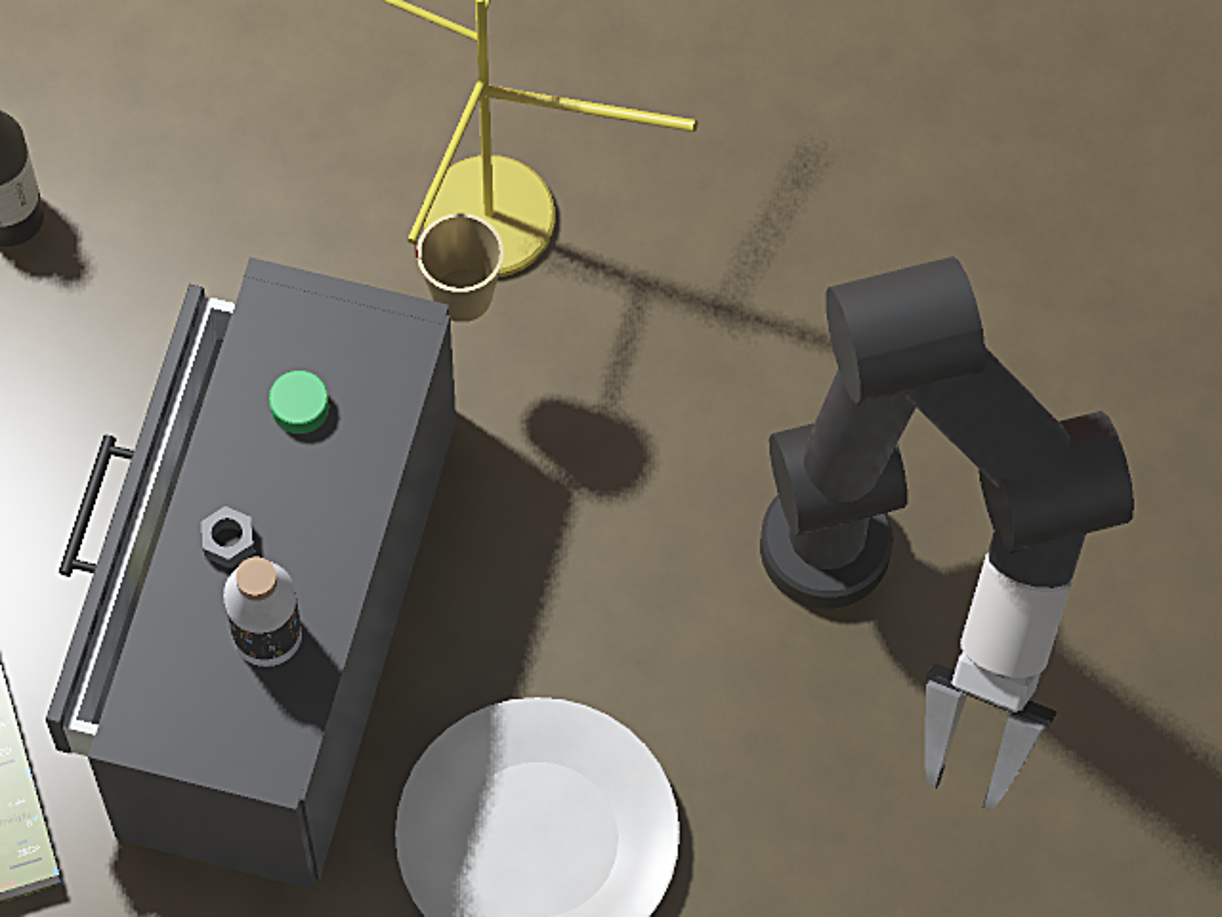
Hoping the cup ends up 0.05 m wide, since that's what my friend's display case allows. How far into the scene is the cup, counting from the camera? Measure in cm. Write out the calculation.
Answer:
Physical size ~ 6.3 cm
Edges: (421, 268), (499, 268)
Size in the image = 499 - 421 = 78 px
Focal length ~ 4010 px
Distance = focal length * physical size / size in the image = 4010 * 6.3 / 78 = 323.9 cm
